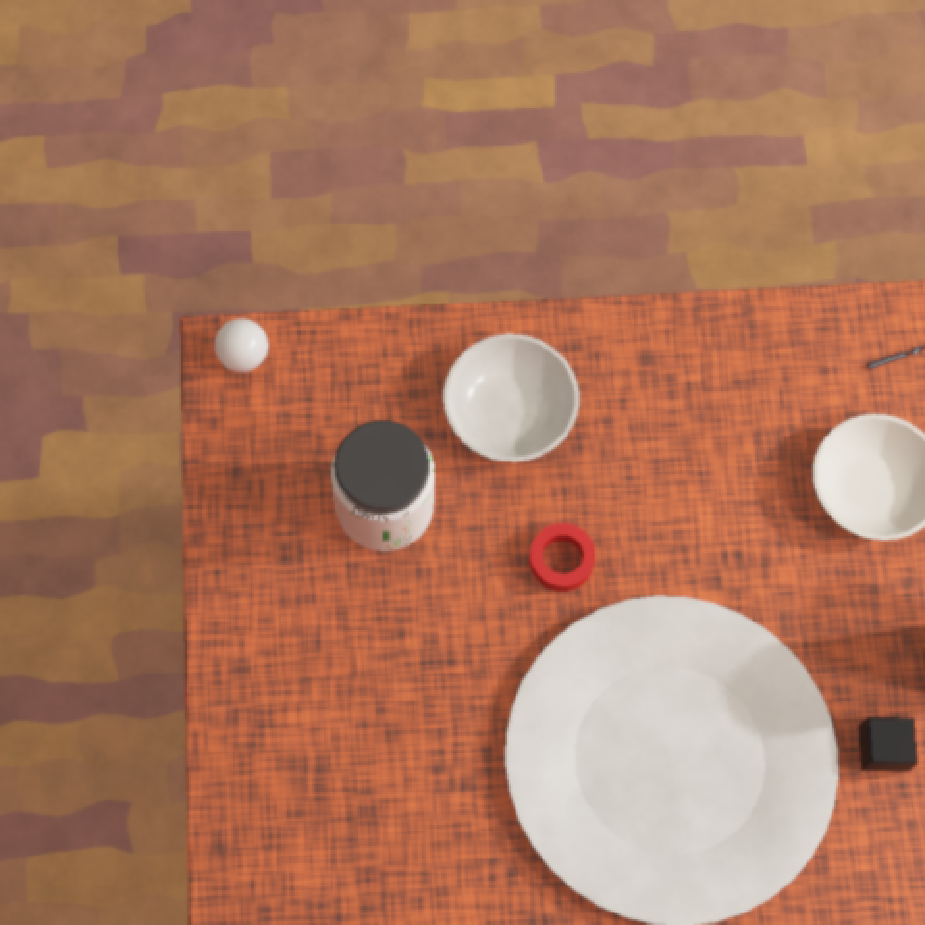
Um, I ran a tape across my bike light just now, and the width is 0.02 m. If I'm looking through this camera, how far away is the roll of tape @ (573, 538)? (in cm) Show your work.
Real size ~ 4.9 cm
Endpoints: (530, 556), (594, 556)
Apparent size = 594 - 530 = 64 px
Focal length ~ 2010 px
Distance from the camera = focal length * real size / apparent size = 2010 * 4.9 / 64 = 153.9 cm
